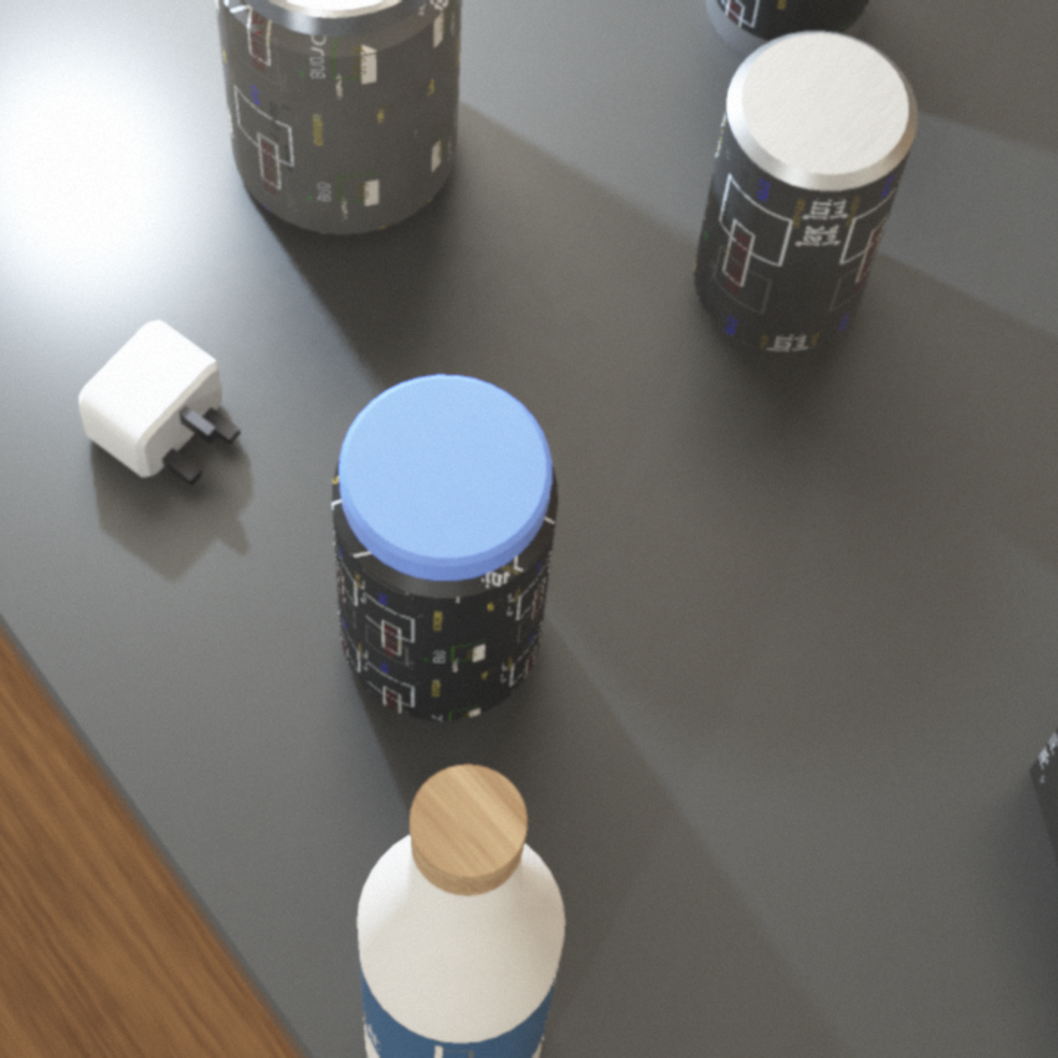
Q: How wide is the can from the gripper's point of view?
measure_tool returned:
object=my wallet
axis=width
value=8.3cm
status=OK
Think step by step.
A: Depth ≈ 88.3 cm
Endpoints: (712, 169), (889, 213)
Size in the image = sqrt((889 - 712)^2 + (213 - 169)^2) = 182 px
Focal length ≈ 2500 px
Actual size = depth * size in the image / focal length = 88.3 * 182 / 2500 = 6.4 cm
